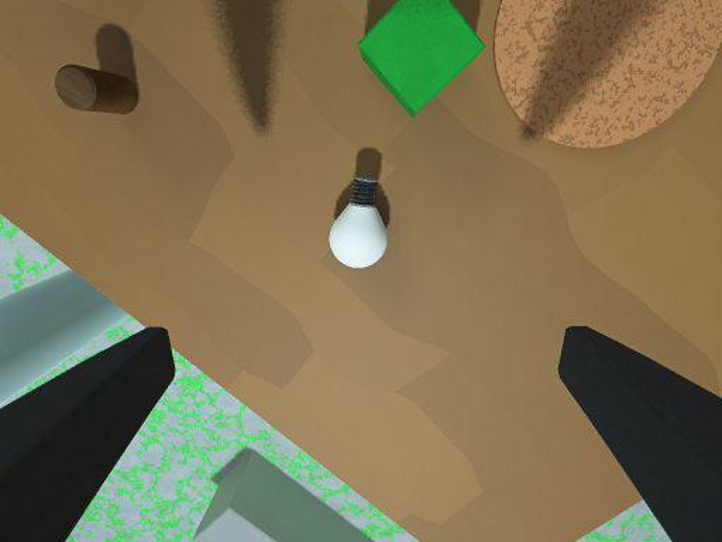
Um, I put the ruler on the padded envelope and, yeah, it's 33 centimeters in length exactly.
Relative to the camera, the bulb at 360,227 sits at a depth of 17.6 centimeters.
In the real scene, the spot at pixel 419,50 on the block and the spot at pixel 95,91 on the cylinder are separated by 12.6 centimeters, point to point.
